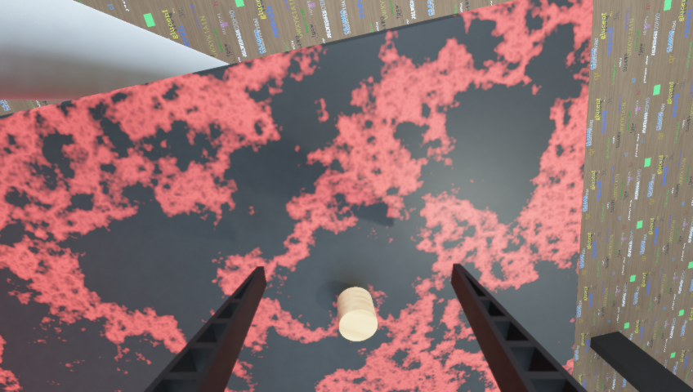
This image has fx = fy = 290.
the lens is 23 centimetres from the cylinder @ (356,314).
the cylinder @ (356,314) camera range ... 23 centimetres
